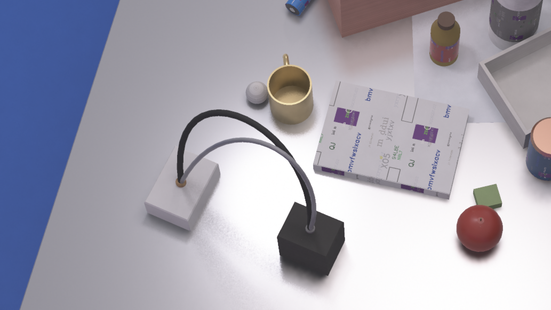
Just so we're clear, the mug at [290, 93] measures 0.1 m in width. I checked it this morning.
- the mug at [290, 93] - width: 0.1 m
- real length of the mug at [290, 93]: 0.16 m
